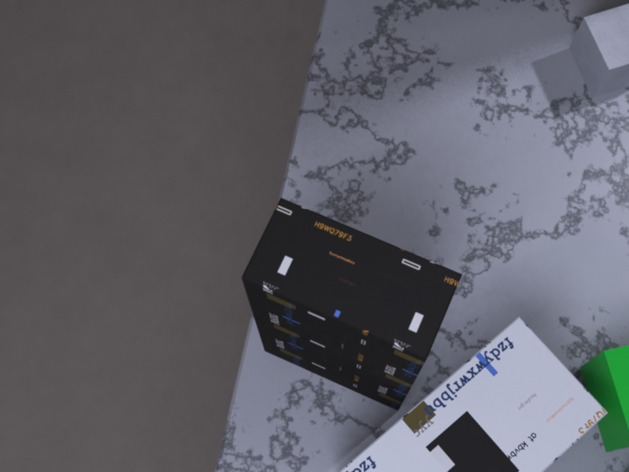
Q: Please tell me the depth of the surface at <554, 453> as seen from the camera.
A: 18.7 inches.
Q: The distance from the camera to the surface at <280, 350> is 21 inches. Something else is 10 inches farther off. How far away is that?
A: 31 inches.
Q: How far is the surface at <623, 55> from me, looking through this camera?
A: 22.6 inches.
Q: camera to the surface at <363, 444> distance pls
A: 21.4 inches.
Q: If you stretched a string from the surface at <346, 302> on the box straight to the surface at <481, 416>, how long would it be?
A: 4.8 inches.
